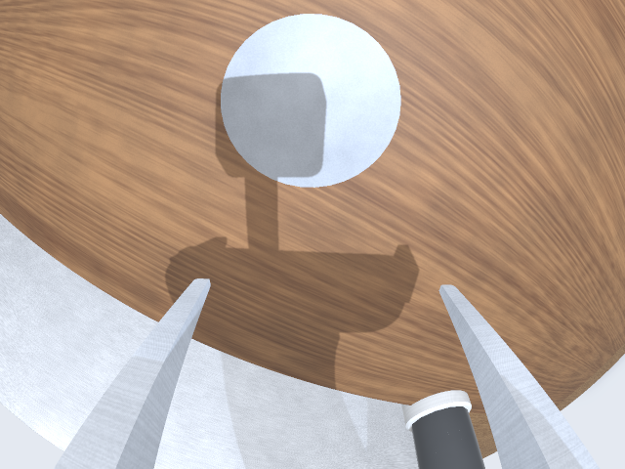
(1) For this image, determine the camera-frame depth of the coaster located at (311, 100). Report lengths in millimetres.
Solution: It's about 132 mm away.
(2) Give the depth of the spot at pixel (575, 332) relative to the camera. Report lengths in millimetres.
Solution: 234 mm.
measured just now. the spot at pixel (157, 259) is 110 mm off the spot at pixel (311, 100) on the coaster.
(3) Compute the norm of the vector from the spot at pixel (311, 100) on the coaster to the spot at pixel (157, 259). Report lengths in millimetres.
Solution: No need to estimate: it's 110 mm.
